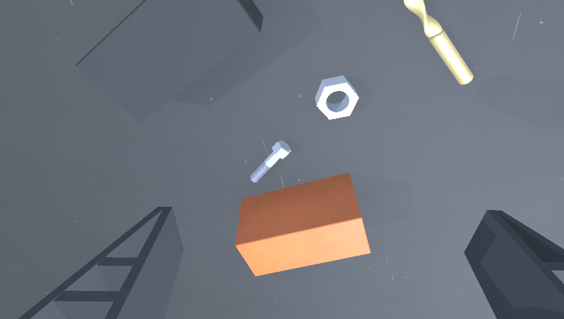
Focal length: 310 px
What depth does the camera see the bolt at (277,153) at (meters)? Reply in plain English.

That's 0.244 m.

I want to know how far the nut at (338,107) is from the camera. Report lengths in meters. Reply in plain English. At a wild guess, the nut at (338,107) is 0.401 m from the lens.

The nut at (338,107) sits about 0.227 m away.

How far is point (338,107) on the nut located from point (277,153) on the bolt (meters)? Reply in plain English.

approx 0.058 m

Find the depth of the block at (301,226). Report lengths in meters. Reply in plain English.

Somewhere near 0.24 m.

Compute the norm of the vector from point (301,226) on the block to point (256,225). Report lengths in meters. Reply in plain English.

Around 0.04 m, point to point.

